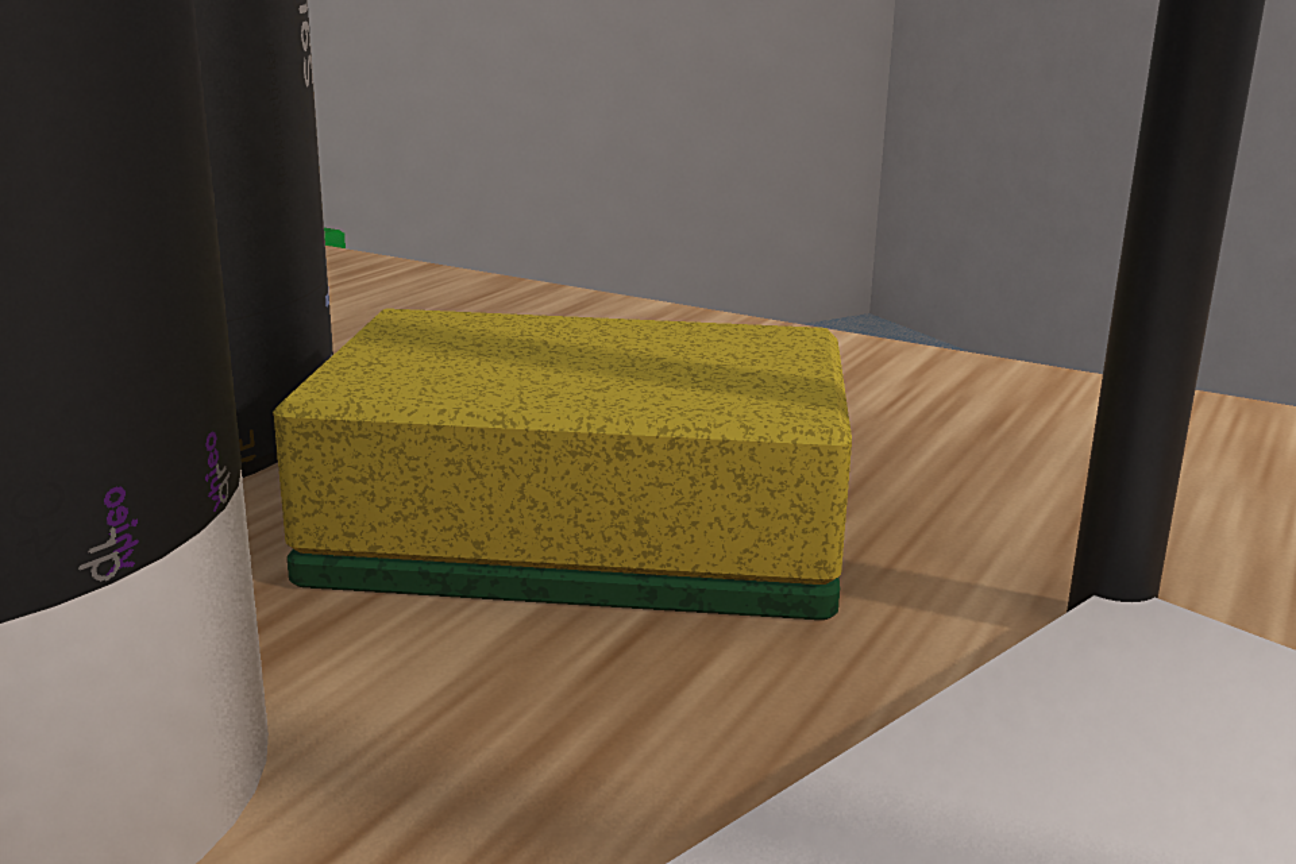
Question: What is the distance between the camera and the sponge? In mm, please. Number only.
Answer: 203

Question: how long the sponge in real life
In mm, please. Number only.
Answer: 92

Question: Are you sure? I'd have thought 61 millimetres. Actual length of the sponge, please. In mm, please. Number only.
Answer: 92

